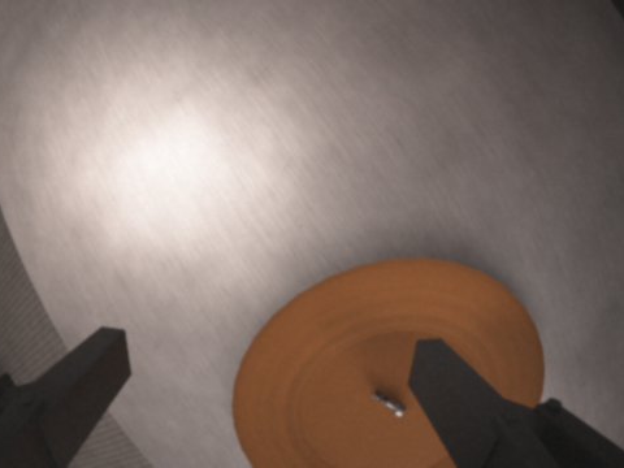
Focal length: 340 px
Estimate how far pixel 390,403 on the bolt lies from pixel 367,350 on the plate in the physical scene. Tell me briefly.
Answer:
~45 mm
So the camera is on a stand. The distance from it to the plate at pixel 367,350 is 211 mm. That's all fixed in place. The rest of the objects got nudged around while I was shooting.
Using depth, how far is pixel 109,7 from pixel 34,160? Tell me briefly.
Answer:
153 mm
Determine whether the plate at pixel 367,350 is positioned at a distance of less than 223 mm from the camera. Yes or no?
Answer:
yes
